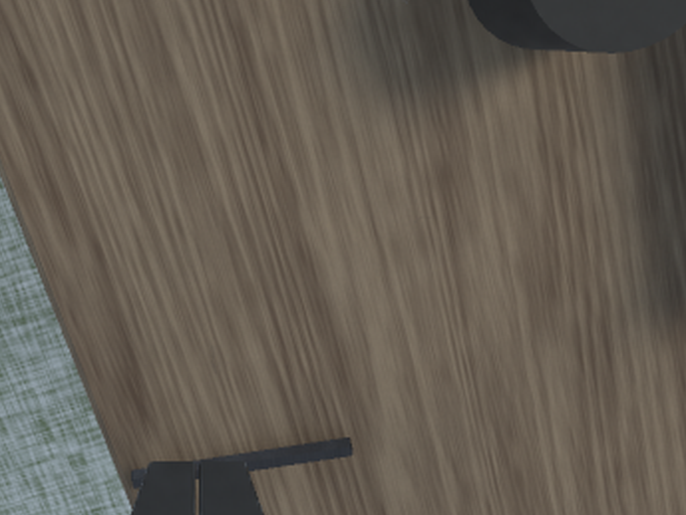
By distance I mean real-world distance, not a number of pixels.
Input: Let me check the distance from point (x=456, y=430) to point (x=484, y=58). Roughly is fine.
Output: 0.09 metres.
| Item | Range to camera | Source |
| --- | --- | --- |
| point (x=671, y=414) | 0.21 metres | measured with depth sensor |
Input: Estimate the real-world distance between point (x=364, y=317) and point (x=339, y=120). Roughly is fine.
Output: 0.05 metres.
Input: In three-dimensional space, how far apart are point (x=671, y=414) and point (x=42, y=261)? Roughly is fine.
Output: 0.16 metres.
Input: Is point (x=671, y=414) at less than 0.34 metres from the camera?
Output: Yes.
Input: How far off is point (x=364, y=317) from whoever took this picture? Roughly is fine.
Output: 0.19 metres.
